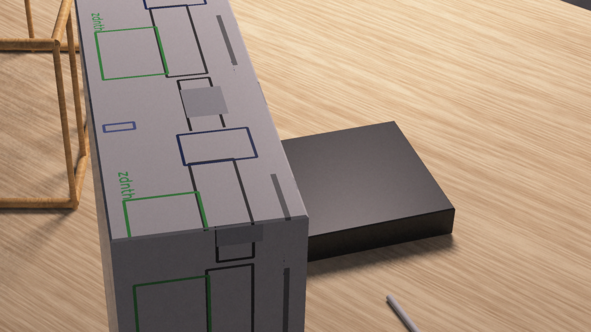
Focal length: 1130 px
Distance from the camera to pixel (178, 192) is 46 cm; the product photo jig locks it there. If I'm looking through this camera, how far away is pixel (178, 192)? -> 46 cm
